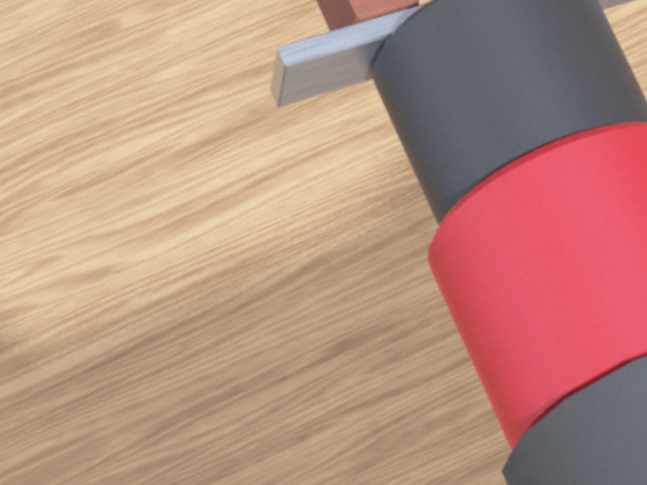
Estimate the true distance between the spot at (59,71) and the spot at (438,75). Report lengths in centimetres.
121.5 cm.
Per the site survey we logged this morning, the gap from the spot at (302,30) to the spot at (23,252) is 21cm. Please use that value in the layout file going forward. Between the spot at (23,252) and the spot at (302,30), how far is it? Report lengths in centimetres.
21 cm.
